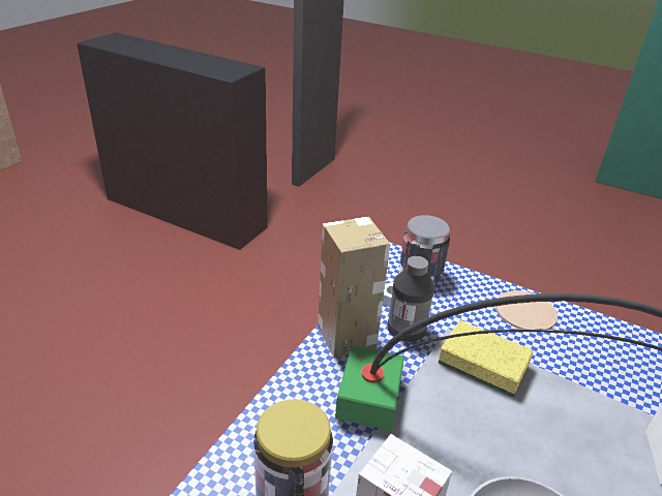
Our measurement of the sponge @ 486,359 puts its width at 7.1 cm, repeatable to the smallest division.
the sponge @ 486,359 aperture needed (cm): 7.1
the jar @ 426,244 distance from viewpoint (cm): 87.7
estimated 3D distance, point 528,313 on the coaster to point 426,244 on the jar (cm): 18.5
